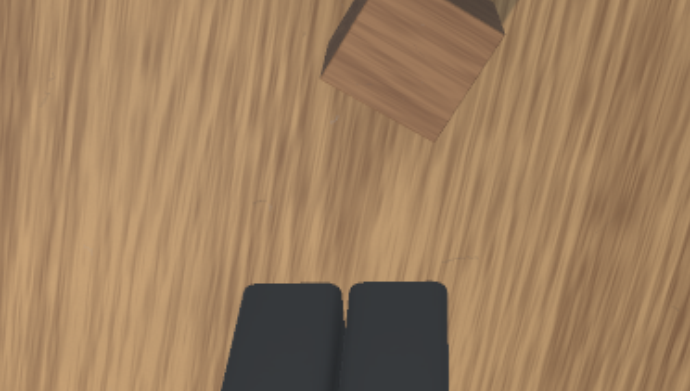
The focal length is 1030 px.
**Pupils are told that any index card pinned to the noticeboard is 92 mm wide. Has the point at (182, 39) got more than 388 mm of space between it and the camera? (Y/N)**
N.

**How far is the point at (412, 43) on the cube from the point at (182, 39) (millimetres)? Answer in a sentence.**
It comes to 67 mm.

